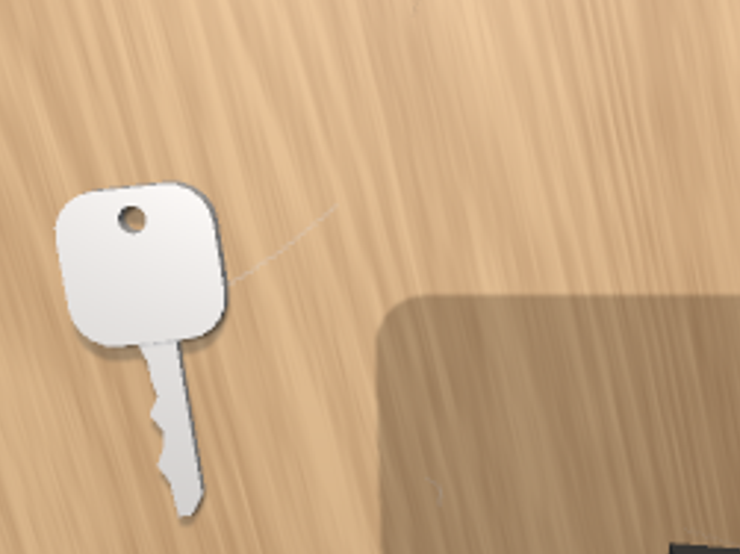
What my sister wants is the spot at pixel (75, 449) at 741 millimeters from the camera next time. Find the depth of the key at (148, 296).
170 millimeters
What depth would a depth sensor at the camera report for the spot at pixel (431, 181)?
165 millimeters
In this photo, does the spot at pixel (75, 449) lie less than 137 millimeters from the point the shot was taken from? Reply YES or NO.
NO
